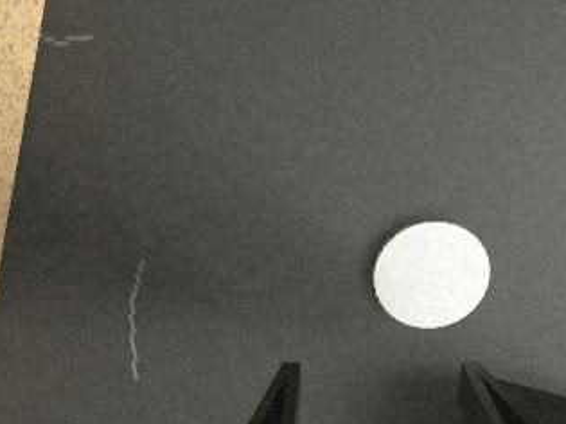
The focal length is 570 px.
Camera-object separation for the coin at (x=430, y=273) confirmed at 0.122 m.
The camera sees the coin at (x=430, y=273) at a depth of 0.122 m.
